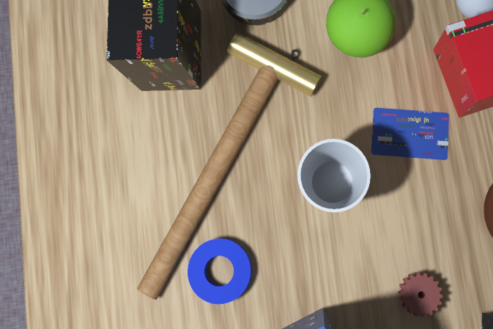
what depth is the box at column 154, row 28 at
79.4cm
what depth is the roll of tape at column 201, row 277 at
87.8cm
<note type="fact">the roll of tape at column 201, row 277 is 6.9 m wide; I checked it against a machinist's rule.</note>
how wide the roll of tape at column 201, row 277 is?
About 6.9cm, going by the photo. Is 6.9 m a typo?
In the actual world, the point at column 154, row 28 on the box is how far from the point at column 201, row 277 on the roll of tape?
28.2cm
